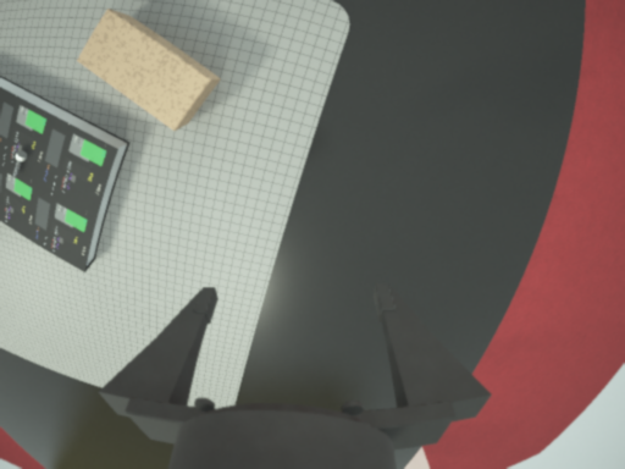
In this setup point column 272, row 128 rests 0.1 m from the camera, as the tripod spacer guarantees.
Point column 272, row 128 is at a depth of 0.1 m.
